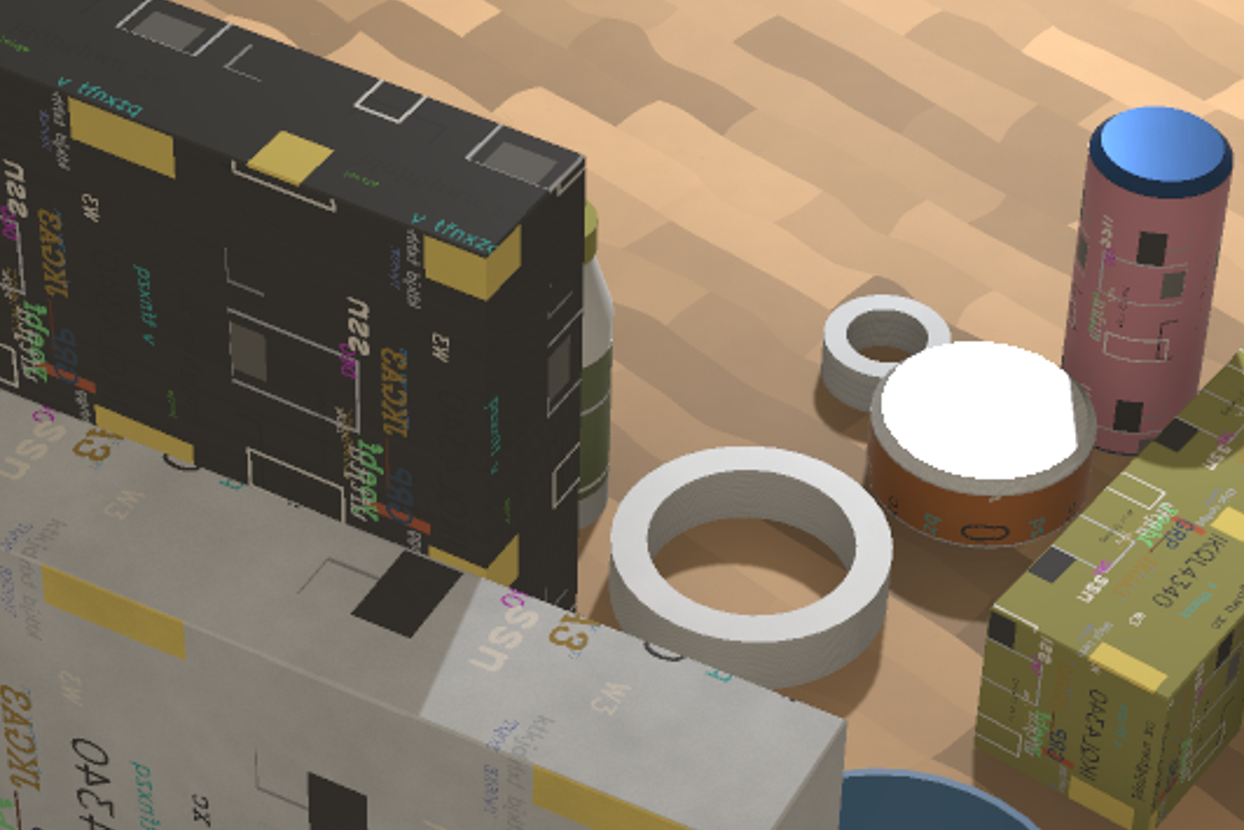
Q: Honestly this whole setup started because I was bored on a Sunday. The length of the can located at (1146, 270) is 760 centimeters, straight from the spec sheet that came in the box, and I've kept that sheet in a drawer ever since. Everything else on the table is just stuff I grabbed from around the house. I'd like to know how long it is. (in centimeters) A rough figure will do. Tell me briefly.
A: 760 centimeters can't be right. It looks like about 14 centimeters.
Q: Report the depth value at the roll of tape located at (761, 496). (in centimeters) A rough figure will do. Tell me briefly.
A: I'd estimate 139 centimeters.
